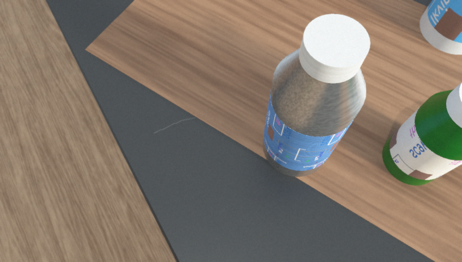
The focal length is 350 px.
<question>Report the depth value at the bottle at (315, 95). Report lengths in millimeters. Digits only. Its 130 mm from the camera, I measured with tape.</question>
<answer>130</answer>
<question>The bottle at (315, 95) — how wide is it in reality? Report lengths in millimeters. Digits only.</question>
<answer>37</answer>
